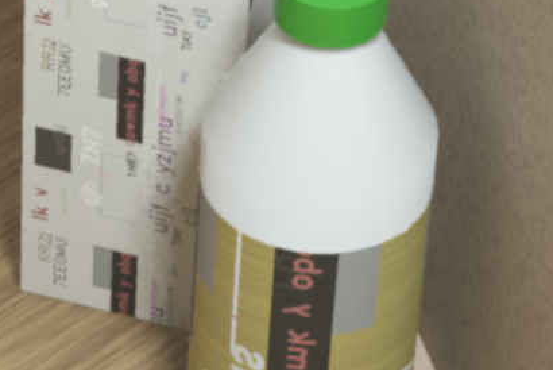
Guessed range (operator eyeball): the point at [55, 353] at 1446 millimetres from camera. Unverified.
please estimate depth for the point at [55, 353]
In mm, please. Around 1147 millimetres
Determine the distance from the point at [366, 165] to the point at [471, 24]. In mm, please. Around 63 millimetres
